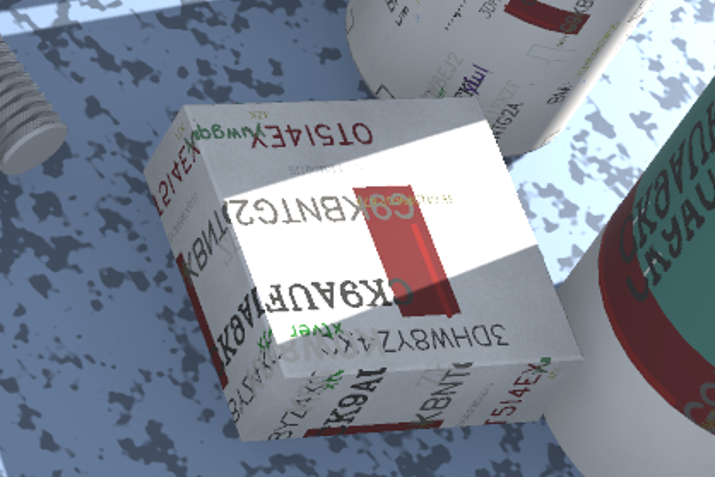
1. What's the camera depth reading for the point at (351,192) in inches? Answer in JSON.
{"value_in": 47.9}
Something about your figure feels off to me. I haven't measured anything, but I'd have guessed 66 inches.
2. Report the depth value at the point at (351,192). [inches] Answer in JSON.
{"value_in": 47.9}
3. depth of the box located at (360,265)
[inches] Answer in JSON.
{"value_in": 47.4}
